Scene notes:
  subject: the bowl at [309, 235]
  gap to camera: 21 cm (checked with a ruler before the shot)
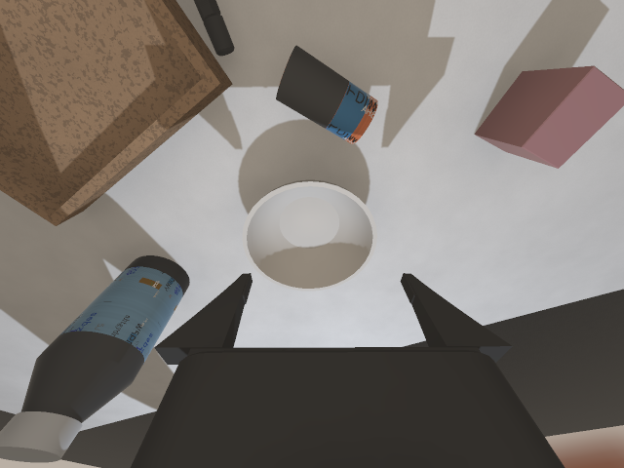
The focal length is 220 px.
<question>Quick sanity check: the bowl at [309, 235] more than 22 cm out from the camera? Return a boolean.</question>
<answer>False</answer>
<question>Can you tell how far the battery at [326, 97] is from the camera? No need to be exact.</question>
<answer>Approx. 13 cm.</answer>
